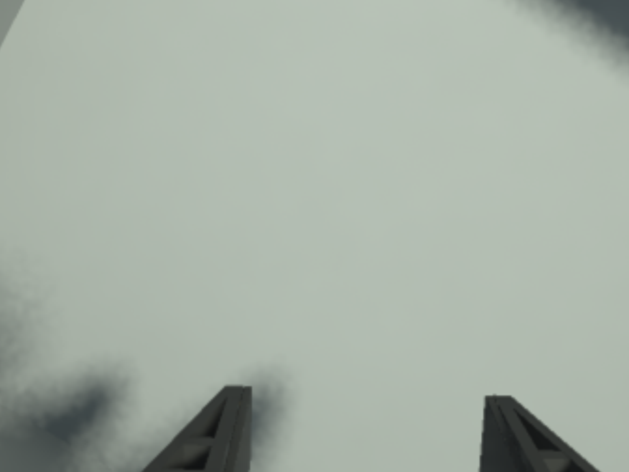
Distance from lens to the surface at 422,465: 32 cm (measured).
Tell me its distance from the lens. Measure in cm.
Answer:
The depth is 32 cm.
